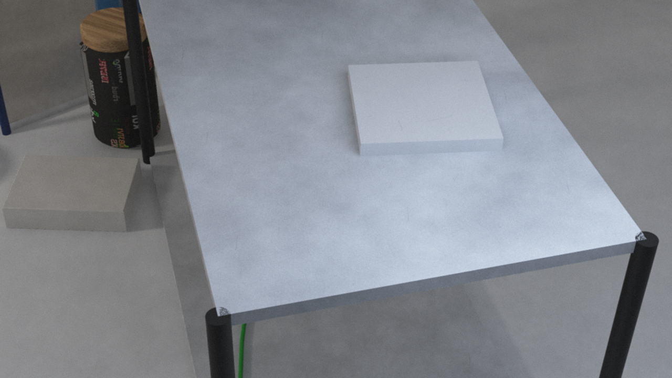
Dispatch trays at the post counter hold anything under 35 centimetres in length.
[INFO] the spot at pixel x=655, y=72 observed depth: 120 centimetres
